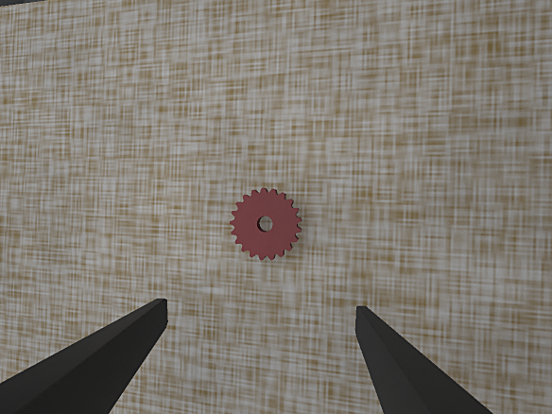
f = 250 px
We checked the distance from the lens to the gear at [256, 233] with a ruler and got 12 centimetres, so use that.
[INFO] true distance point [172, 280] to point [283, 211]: 7 centimetres
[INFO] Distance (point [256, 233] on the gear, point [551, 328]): 13 centimetres
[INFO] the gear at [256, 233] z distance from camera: 12 centimetres
